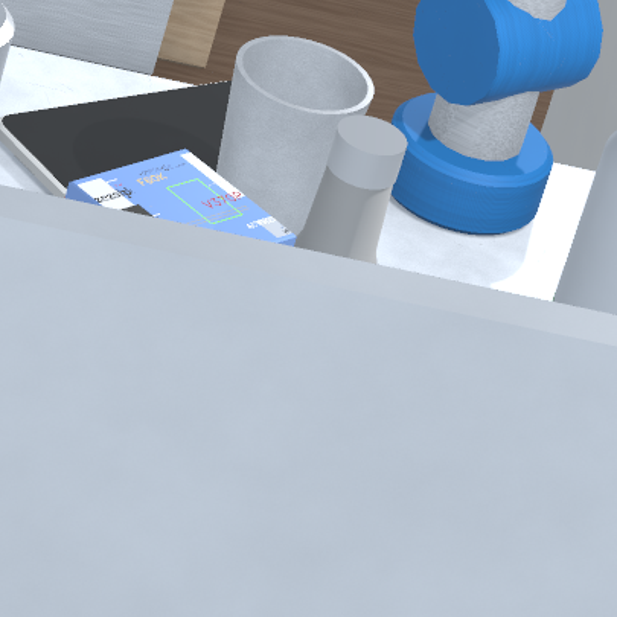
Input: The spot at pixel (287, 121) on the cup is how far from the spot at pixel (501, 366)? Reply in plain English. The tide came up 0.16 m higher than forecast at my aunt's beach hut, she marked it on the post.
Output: 0.71 m
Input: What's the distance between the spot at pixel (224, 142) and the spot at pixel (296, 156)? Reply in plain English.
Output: About 0.04 m apart.
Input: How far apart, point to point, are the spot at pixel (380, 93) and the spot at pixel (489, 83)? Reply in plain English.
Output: ~1.9 m
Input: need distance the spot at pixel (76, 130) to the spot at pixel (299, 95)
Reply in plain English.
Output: My estimate is 0.12 m.
